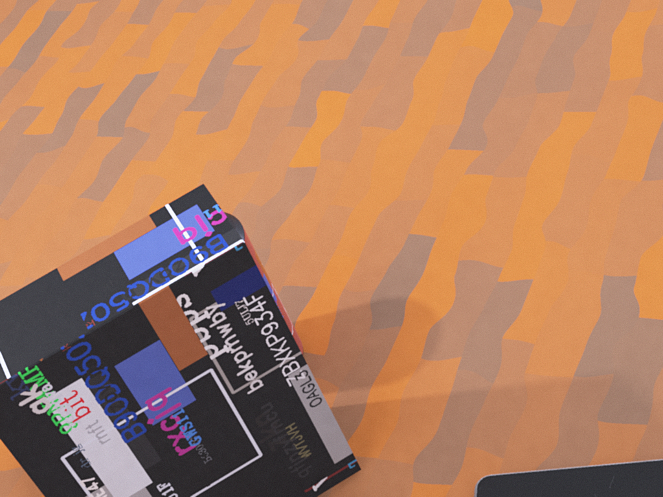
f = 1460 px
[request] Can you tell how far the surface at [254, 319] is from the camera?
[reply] 0.804 meters
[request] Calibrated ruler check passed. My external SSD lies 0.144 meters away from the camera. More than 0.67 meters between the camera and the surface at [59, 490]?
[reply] Yes
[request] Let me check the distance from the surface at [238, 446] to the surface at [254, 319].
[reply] 0.091 meters
